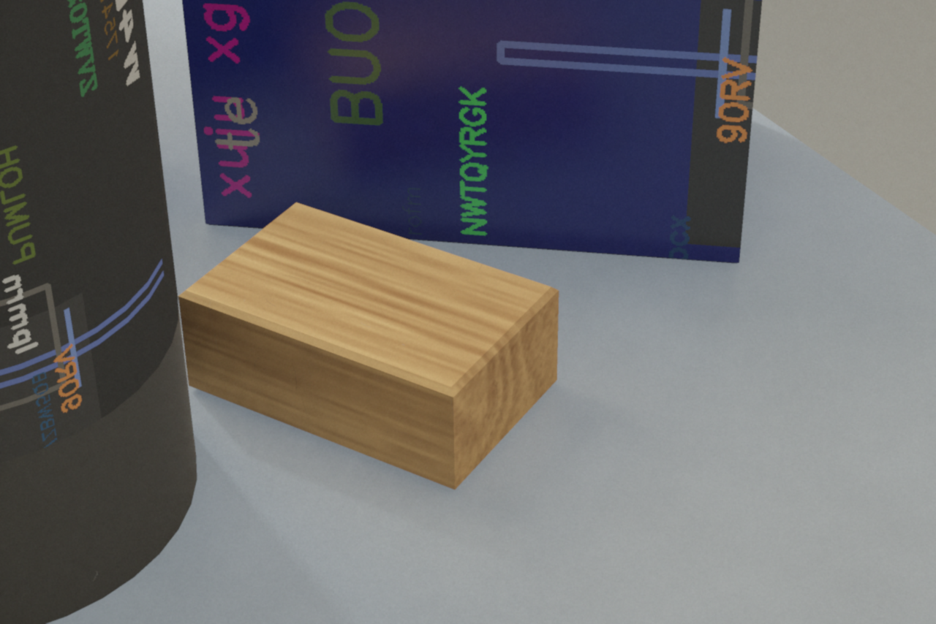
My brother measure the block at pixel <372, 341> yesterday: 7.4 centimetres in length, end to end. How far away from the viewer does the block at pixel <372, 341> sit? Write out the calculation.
Real span = 7.4 cm (as stated)
Edge pixels: (208, 273), (537, 401)
Span in the image = sqrt((537 - 208)**2 + (401 - 273)**2) = 353 px
Focal length ~ 1930 px
Distance from the camera = focal length * real span / span in the image = 1930 * 7.4 / 353 = 40.5 cm
